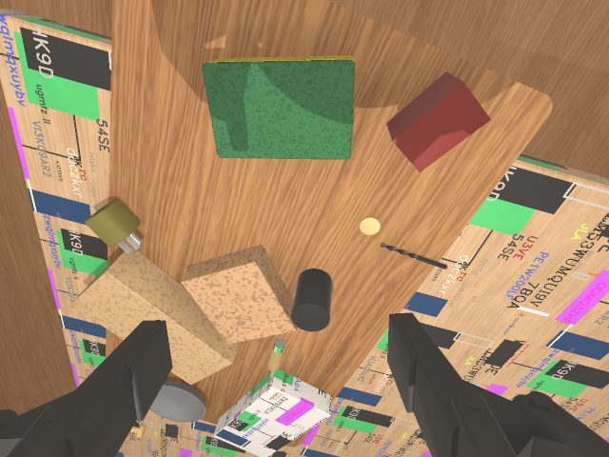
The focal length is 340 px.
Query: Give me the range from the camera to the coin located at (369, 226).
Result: 31.8 centimeters
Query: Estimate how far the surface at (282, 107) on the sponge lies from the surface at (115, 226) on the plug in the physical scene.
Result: 20 centimeters
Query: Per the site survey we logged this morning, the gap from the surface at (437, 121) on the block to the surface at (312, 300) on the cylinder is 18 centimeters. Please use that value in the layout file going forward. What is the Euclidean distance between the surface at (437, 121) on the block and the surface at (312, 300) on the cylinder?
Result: 18 centimeters
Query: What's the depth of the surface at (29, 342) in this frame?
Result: 160 centimeters
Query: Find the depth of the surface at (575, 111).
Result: 80.6 centimeters
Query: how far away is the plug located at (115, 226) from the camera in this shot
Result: 30.9 centimeters
